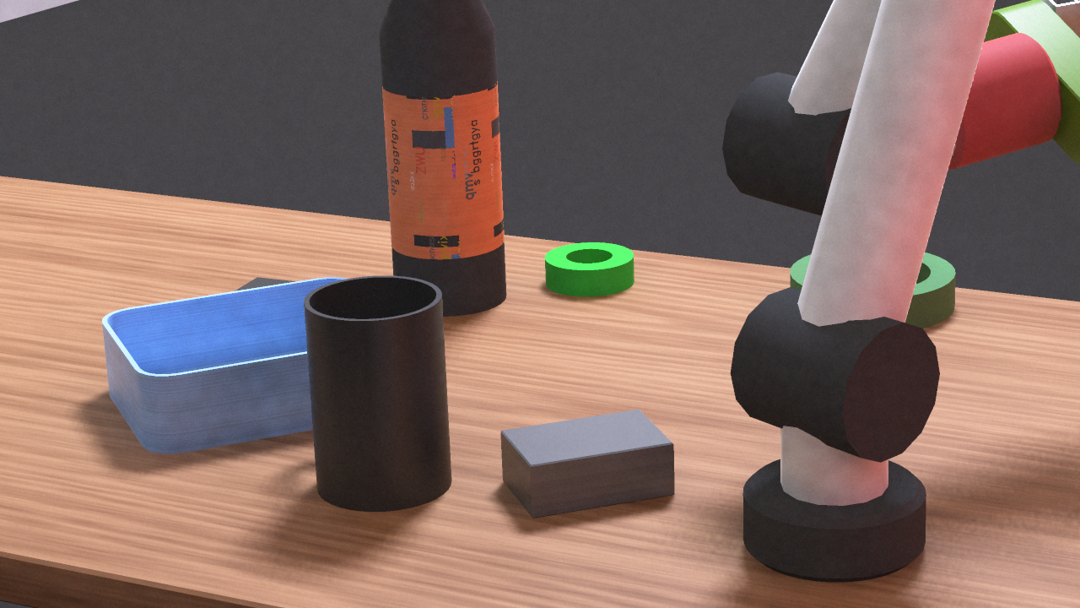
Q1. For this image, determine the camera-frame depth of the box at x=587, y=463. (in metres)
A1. Approx. 1.3 meters.

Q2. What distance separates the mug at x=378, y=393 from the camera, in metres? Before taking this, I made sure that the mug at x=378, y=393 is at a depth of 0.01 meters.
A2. About 1.3 meters, going by the photo. Is 0.01 meters a typo?

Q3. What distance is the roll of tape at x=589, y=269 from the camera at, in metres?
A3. Approx. 1.64 meters.

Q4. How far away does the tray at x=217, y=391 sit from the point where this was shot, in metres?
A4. Approx. 1.41 meters.

